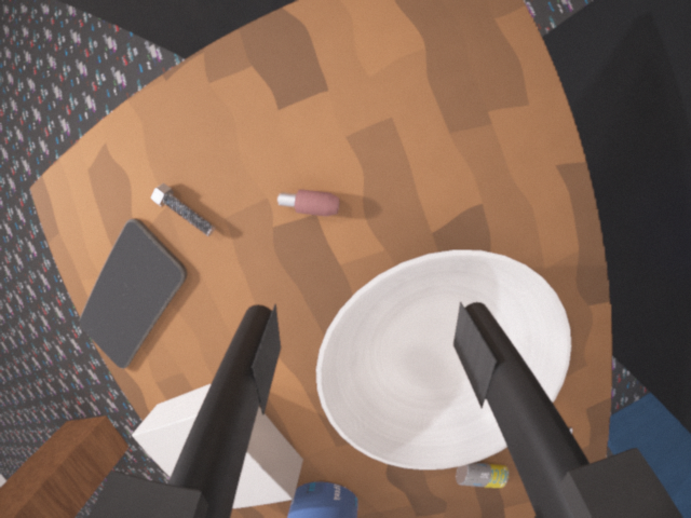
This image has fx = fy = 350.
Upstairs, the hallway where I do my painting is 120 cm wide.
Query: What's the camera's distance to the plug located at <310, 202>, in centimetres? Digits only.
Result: 23.3
